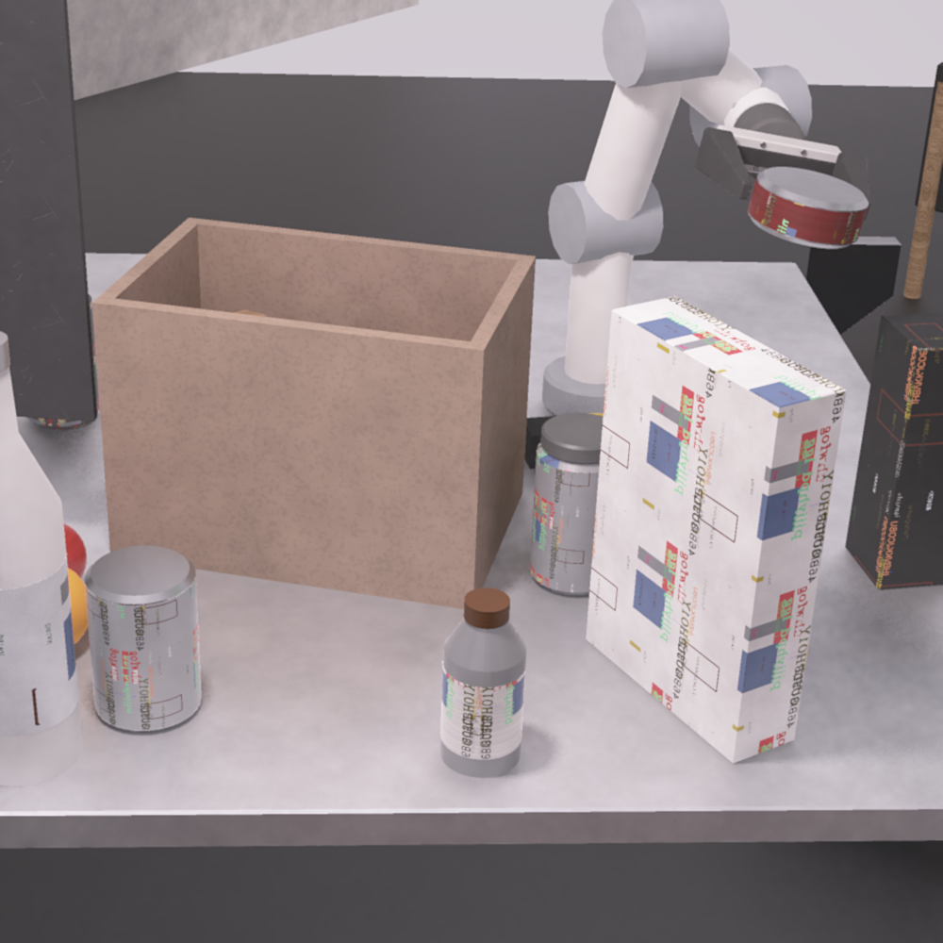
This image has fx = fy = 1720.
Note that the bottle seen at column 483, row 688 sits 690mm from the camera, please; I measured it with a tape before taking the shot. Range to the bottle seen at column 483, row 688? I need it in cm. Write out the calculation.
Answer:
Distance = 69.0 cm (given)
There's nothing to calculate: the depth is 69.0 cm.
